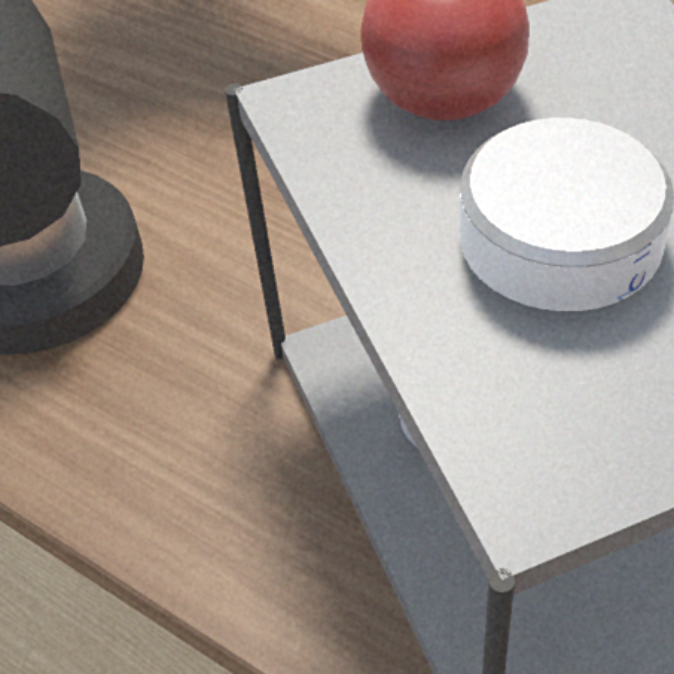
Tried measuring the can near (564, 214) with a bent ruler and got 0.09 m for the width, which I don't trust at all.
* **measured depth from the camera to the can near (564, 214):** 0.43 m.
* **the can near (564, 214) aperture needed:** 0.08 m.
